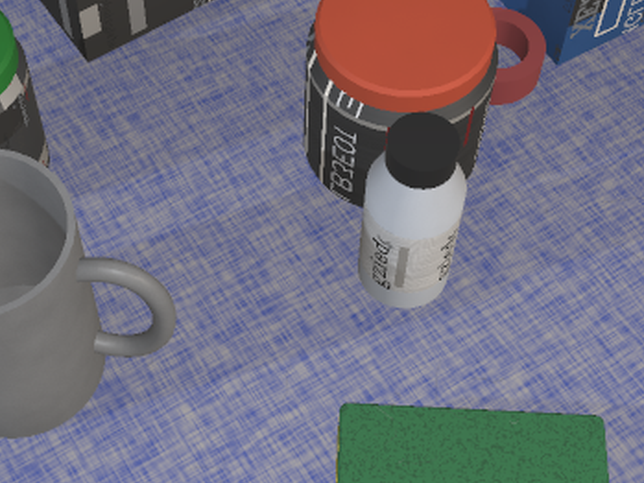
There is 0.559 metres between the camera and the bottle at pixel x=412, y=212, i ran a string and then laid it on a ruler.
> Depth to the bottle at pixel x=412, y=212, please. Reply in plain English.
The scene depth at the bottle at pixel x=412, y=212 is 0.559 metres.
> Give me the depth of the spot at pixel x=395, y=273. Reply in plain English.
The distance between the lens and the spot at pixel x=395, y=273 is 0.598 metres.
